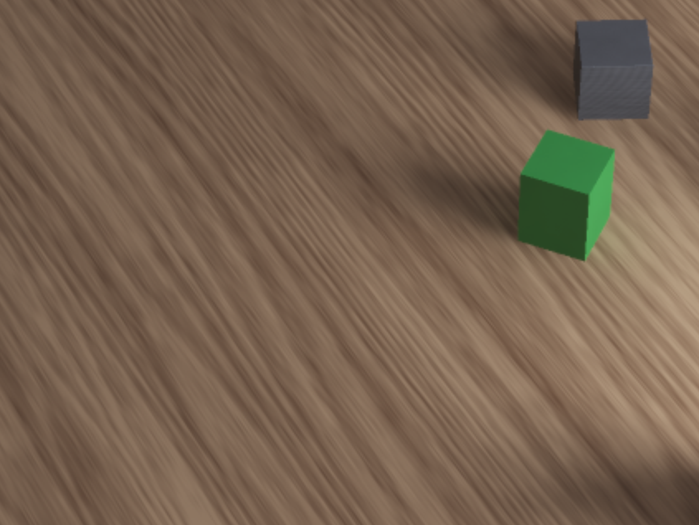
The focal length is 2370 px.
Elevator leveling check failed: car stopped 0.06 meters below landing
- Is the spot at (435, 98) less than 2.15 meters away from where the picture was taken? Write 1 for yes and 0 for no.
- 1
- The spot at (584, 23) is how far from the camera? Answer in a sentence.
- Seen from the camera, the spot at (584, 23) lies at a depth of 1.81 meters.
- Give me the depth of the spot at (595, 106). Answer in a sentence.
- The spot at (595, 106) is at a depth of 1.8 meters.
